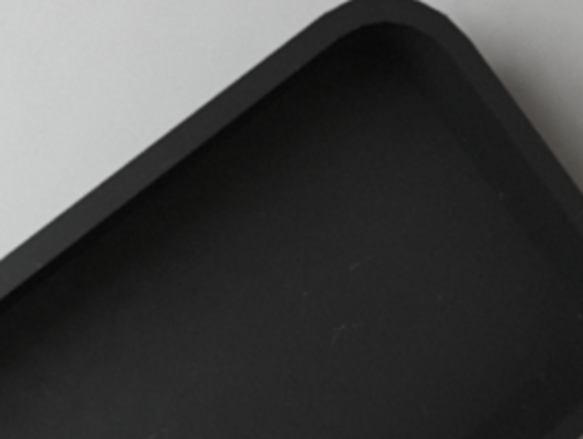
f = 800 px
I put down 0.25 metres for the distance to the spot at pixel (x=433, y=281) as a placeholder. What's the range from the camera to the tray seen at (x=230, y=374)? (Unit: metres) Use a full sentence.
Relative to the camera, the tray seen at (x=230, y=374) sits at a depth of 0.236 metres.
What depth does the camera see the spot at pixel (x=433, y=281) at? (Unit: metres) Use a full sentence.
The distance from the camera to the spot at pixel (x=433, y=281) is 0.245 metres.
